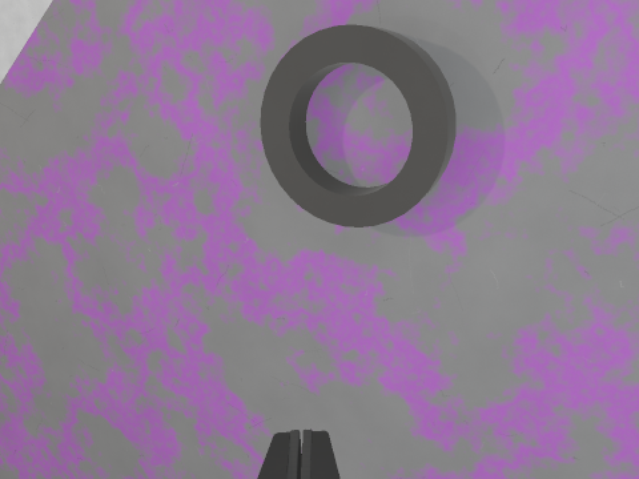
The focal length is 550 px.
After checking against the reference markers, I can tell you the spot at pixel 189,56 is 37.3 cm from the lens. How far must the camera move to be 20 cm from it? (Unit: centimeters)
17.3 cm.
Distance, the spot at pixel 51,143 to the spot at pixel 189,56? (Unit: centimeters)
Approximately 15.4 cm.
